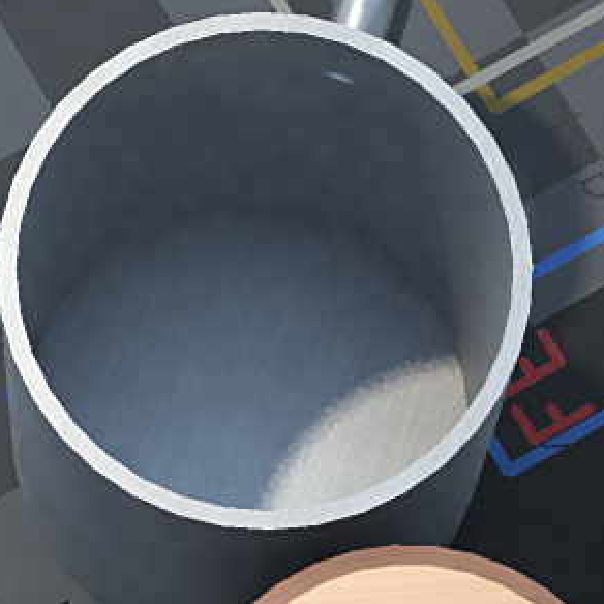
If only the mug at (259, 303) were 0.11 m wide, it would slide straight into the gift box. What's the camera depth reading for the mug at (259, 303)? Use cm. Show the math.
Real span ≈ 9.3 cm
Endpoints: (10, 408), (514, 183)
Span in pixels = sqrt((514 - 10)^2 + (408 - 183)^2) = 552 px
Focal length ≈ 4970 px
Distance from the camera = focal length * real span / span in pixels = 4970 * 9.3 / 552 = 83.7 cm
